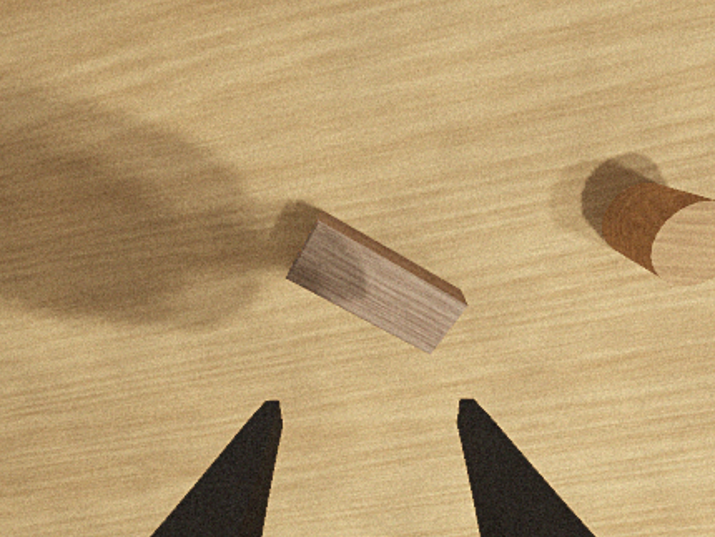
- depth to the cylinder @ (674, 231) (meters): 0.17
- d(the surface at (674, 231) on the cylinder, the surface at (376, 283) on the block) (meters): 0.13
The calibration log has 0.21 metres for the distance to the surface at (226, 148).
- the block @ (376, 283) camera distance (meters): 0.21
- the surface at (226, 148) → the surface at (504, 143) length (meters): 0.13
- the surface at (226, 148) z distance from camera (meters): 0.21
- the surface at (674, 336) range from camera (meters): 0.24
